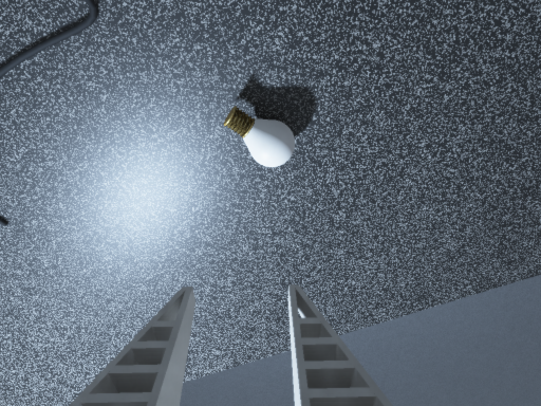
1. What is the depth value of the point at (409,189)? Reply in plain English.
The depth is 298 millimeters.
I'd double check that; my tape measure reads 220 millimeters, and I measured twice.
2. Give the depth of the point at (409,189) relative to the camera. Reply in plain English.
Using the given value, 220 millimeters.
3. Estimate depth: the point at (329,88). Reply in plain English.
178 millimeters.
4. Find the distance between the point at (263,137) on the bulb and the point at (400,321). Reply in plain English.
1551 millimeters
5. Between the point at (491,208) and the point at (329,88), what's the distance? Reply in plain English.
149 millimeters
